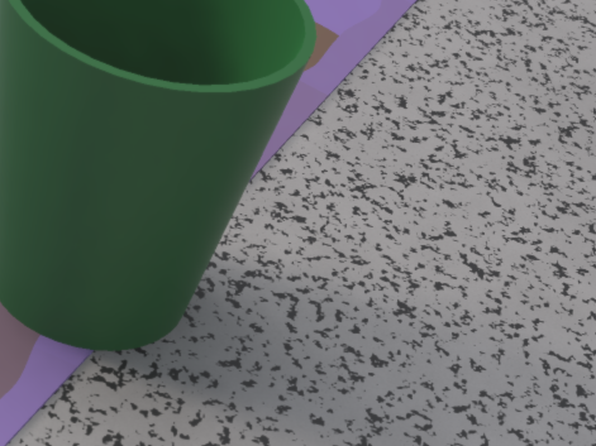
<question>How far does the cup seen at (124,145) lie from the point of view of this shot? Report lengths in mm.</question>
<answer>440 millimetres.</answer>
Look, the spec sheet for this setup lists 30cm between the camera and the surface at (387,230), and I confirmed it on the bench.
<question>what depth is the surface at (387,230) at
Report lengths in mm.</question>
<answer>300 millimetres.</answer>
